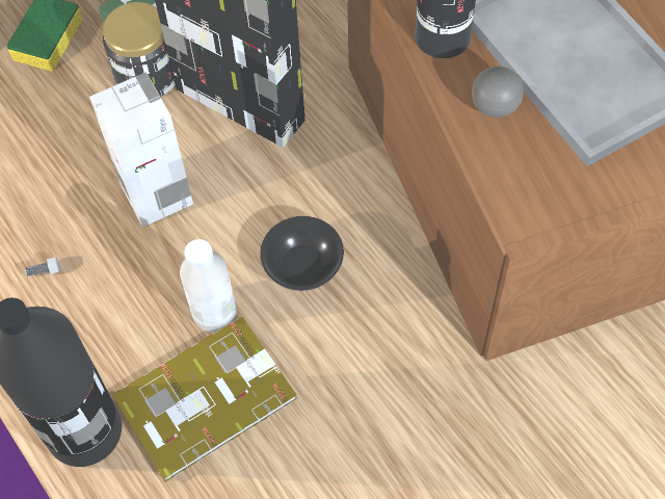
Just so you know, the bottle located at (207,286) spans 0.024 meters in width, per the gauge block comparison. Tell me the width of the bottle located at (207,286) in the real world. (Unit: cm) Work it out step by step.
Physical span = 2.4 cm (from the question)
There's nothing to calculate: the width is 2.4 cm.
